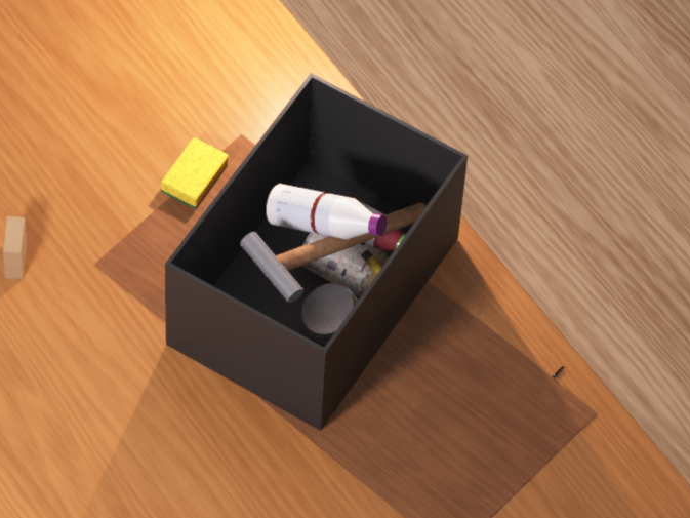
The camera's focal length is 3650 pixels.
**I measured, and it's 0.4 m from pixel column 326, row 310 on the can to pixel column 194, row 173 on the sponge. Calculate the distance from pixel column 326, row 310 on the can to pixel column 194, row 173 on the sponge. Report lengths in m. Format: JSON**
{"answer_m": 0.4}

